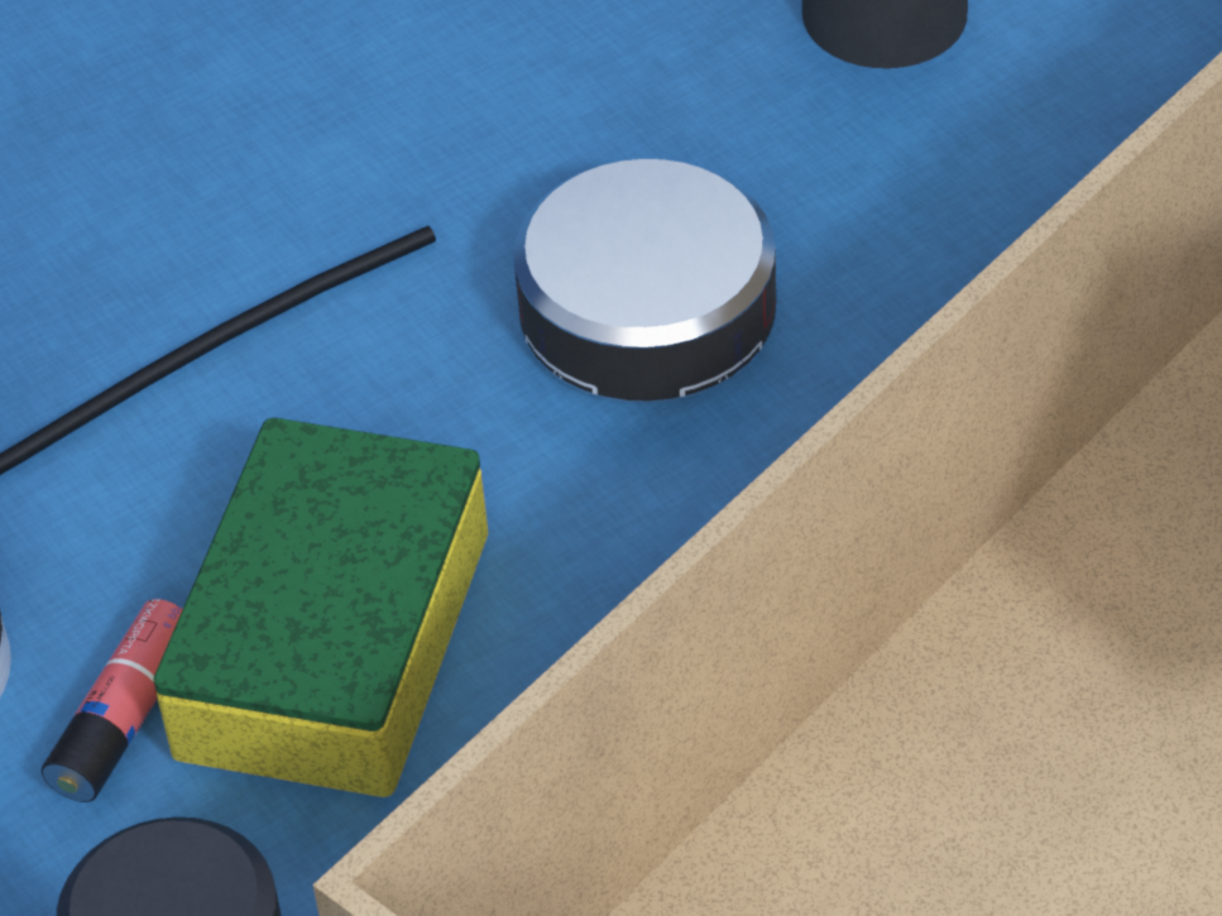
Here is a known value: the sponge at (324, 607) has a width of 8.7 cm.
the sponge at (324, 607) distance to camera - 116.3 cm
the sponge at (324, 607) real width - 8.7 cm
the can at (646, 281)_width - 9.5 cm
